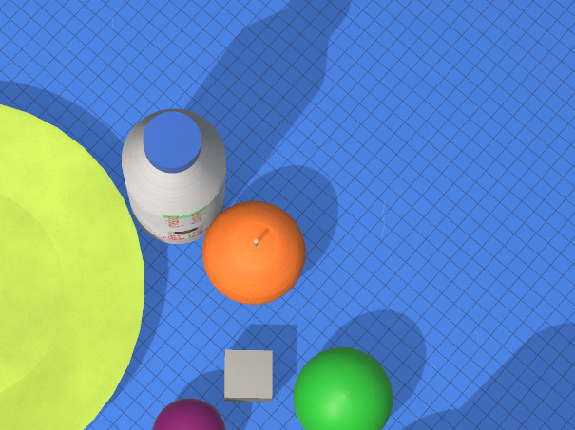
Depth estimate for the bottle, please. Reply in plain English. Relative to the camera, the bottle sits at a depth of 85.2 centimetres.
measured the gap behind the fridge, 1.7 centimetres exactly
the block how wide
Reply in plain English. For the block, the width is 2.7 centimetres.
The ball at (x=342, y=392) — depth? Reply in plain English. The ball at (x=342, y=392) is at a depth of 89.8 centimetres.
